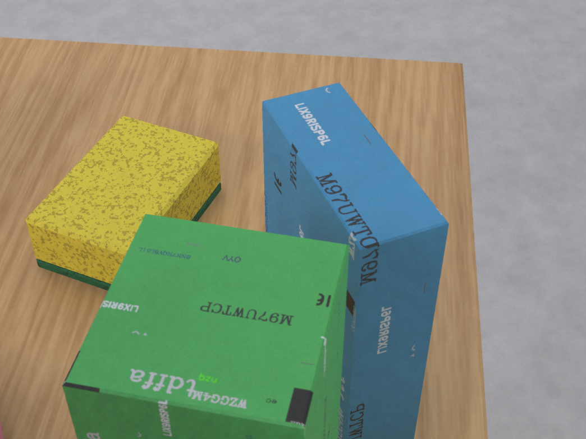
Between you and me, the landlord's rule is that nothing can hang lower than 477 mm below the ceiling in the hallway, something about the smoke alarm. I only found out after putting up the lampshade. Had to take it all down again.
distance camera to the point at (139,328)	277 mm
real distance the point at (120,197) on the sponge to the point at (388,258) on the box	230 mm
